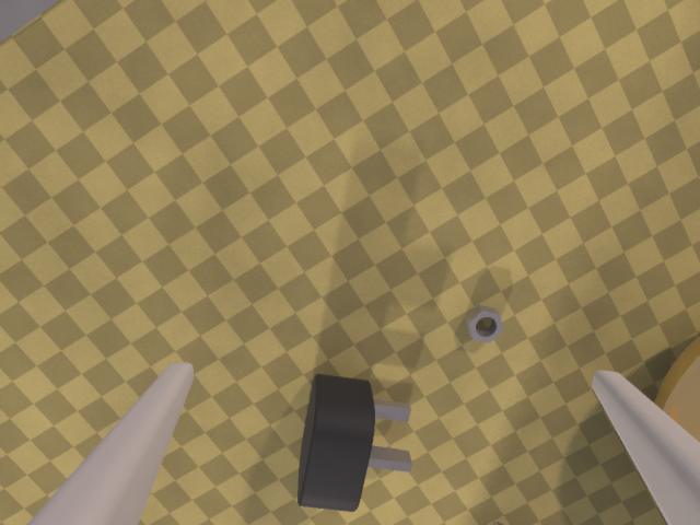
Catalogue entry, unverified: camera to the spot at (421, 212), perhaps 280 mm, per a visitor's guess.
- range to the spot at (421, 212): 226 mm
